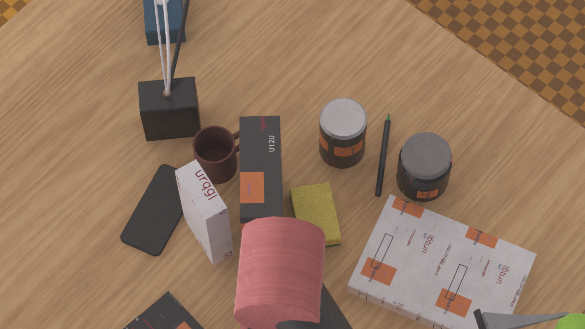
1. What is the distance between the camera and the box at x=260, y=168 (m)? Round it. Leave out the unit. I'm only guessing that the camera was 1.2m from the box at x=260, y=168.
1.9
